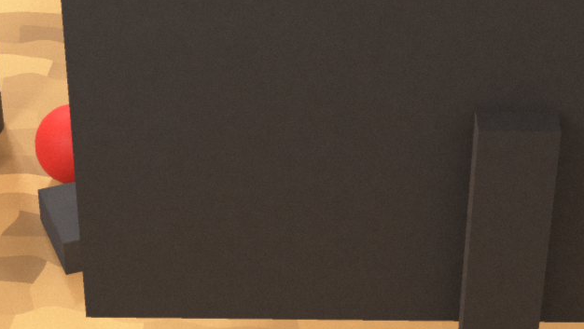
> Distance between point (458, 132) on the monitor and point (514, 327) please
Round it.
6 inches.
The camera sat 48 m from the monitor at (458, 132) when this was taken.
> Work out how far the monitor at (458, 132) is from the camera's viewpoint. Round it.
Roughly 48 inches. The 48 m figure must have the wrong number or unit.
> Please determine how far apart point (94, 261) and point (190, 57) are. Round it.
7 inches.
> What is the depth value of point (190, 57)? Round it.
47 inches.
